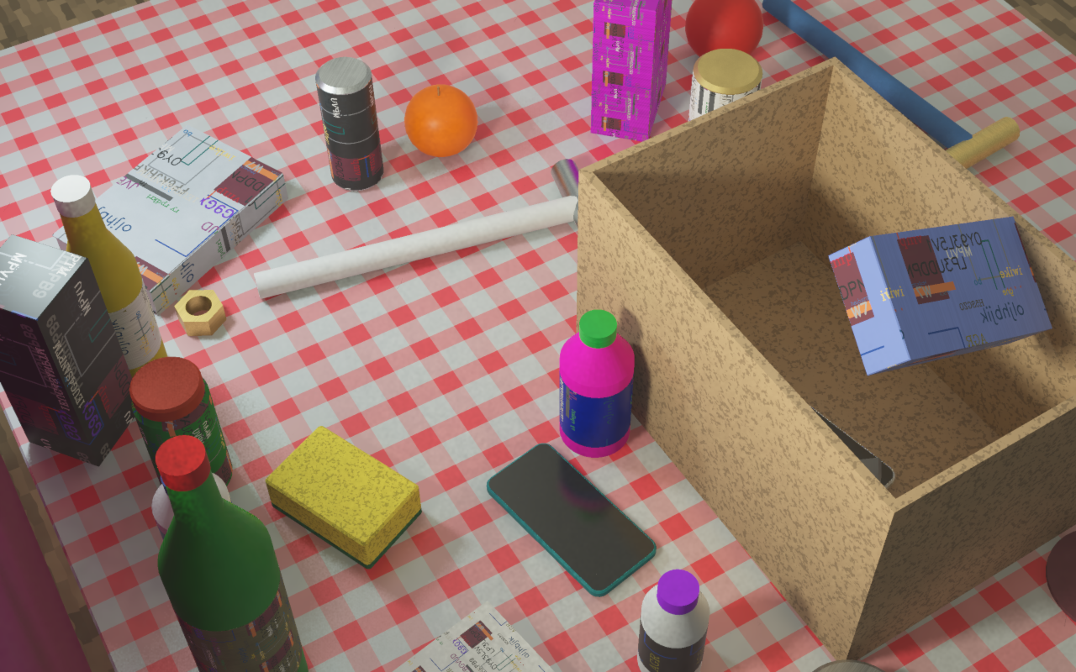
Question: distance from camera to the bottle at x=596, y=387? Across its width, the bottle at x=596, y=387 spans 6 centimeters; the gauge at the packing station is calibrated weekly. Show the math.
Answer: Actual span ≈ 6.0 cm (your figure)
Edge pixels: (559, 382), (632, 384)
Span in the image = √((632 − 559)² + (384 − 382)²) = 73 px
Focal length ≈ 1450 px
Depth = focal length × actual span / span in the image = 1450 × 6.0 / 73 = 119.2 cm
